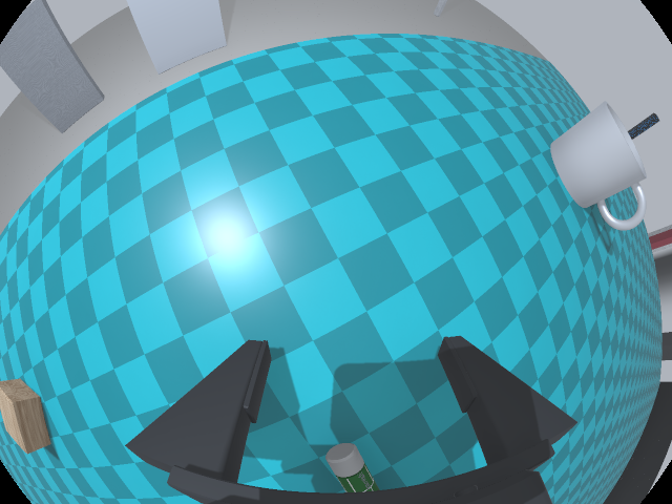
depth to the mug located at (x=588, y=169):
12 centimeters.
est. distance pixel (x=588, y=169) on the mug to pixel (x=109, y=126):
39 centimeters.
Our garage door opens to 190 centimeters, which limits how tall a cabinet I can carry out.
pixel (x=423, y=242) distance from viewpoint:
12 centimeters.
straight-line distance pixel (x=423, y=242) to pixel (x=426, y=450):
11 centimeters.
